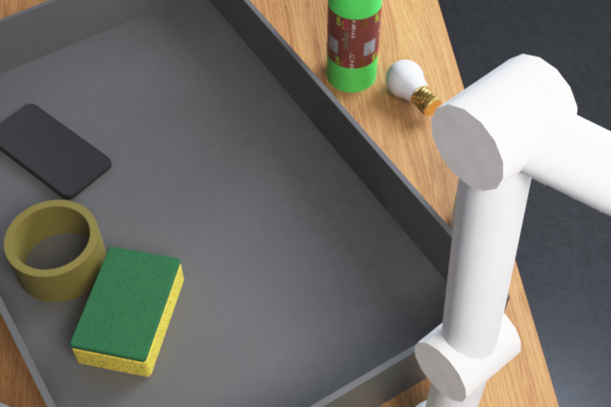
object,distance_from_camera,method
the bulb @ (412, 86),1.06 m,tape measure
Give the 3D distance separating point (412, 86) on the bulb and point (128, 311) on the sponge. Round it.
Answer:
0.41 m
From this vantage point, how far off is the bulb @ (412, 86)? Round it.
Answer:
The stated value is 1.06 m.
